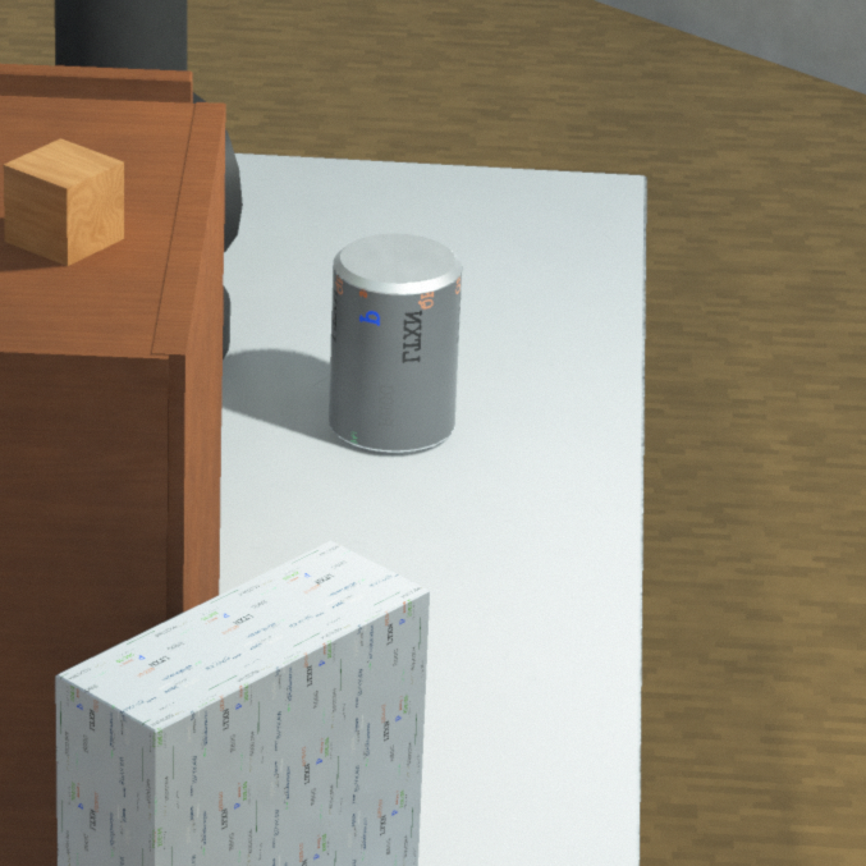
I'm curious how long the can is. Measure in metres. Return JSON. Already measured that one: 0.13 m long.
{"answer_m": 0.13}
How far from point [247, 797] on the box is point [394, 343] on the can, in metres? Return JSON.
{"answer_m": 0.61}
